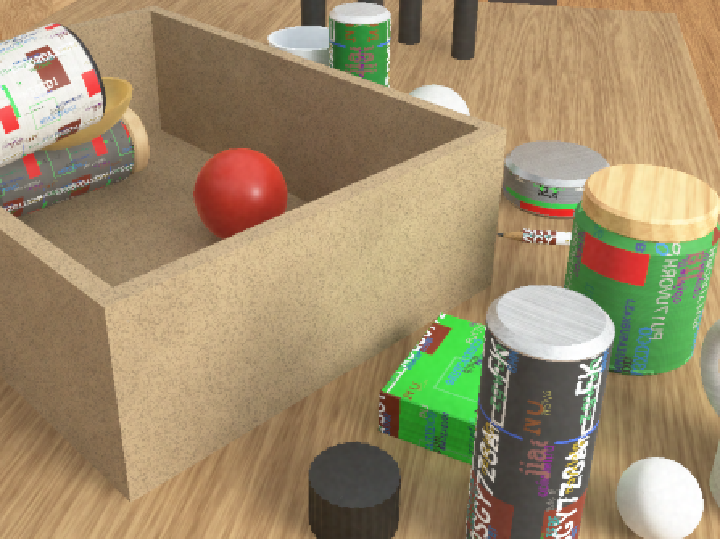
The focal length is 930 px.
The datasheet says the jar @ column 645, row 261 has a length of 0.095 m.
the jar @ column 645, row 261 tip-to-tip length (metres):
0.095
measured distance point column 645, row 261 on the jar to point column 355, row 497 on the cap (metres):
0.162
